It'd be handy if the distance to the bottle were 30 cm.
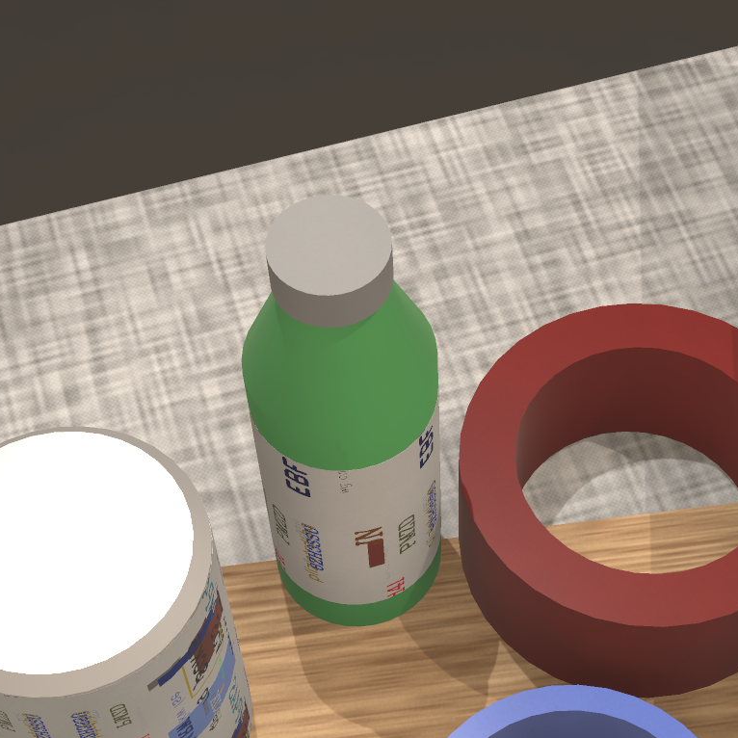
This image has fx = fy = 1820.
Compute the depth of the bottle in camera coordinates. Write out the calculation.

Physical size ~ 4.9 cm
Edge pixels: (250, 413), (439, 407)
Size in pixels = sqrt((439 - 250)**2 + (413 - 407)**2) = 189 px
Depth = focal length * physical size / size in pixels = 1820 * 4.9 / 189 = 47.2 cm
